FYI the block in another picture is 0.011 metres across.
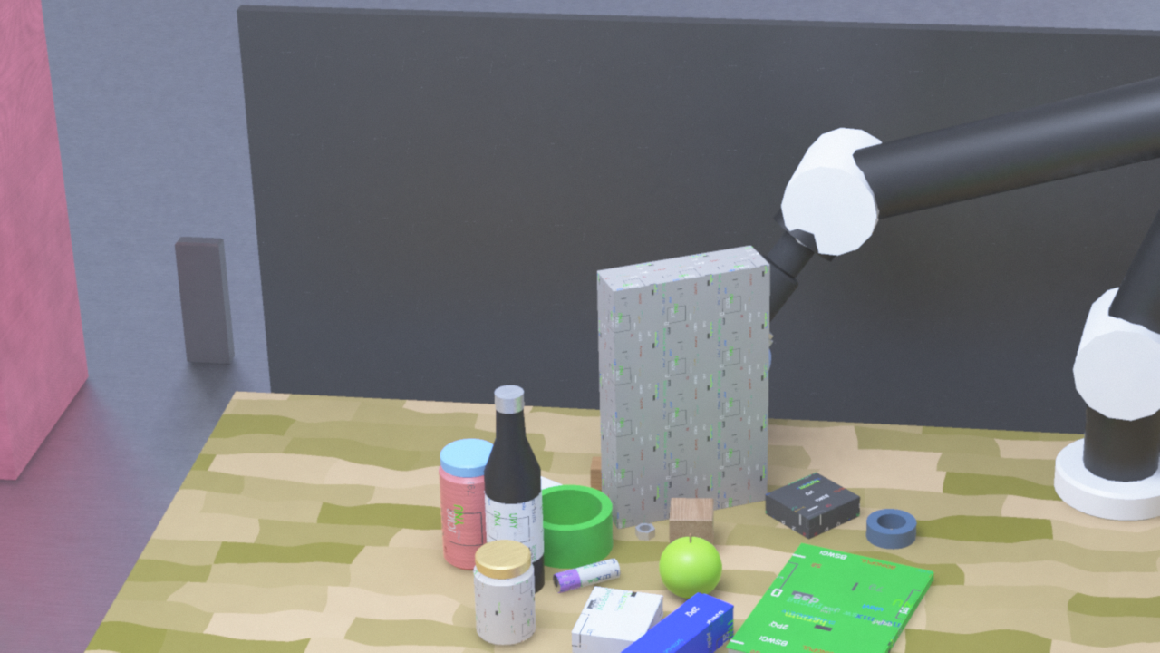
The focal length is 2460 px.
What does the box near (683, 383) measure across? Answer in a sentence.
It measures about 0.19 metres.
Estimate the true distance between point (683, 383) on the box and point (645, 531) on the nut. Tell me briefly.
About 0.17 metres, straight-line.
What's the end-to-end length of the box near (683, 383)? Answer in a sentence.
I'd put the box near (683, 383) at 0.28 metres.
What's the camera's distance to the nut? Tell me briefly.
Somewhere near 2.7 metres.
